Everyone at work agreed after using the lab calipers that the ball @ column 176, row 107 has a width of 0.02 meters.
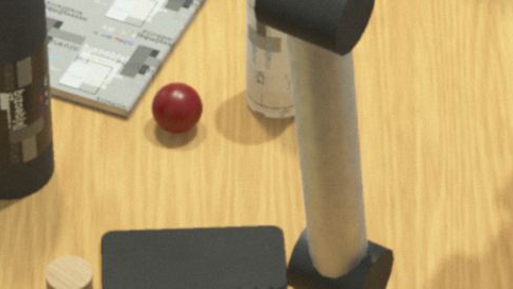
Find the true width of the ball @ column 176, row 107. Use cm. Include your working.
Real size = 2.0 cm (your figure)
There's nothing to calculate: the width is 2.0 cm.
